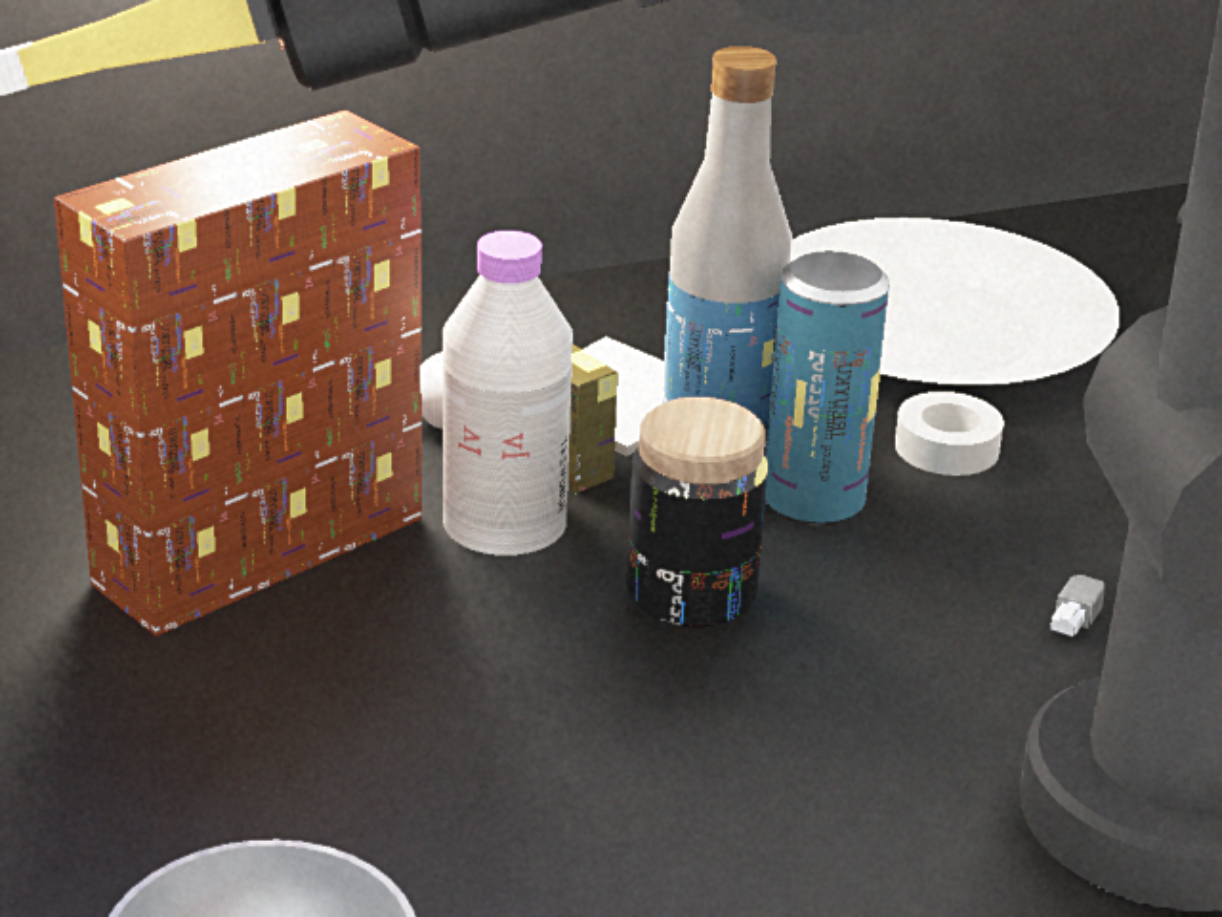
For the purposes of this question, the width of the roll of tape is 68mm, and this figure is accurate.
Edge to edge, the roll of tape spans 68mm.
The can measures 67mm across.
